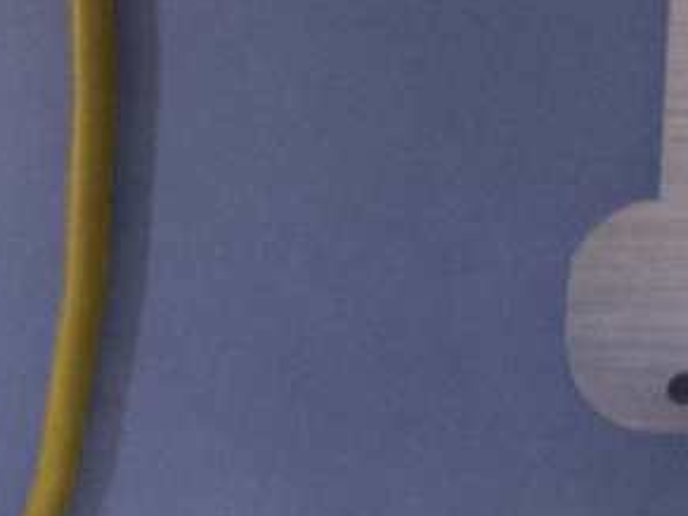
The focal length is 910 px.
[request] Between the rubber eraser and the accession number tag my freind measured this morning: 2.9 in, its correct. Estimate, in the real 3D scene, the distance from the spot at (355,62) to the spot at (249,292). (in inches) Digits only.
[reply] 1.1
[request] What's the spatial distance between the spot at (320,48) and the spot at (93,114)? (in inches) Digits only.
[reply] 1
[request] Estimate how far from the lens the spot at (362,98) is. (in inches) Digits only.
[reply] 4
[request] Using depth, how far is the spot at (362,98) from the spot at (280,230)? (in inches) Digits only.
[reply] 0.7
